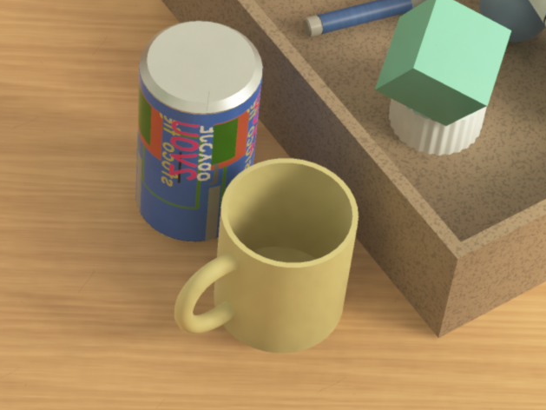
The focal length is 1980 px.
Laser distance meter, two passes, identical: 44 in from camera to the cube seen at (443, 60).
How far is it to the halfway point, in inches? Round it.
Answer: 22 in
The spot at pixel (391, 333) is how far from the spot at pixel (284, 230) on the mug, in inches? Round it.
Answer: Around 3 in
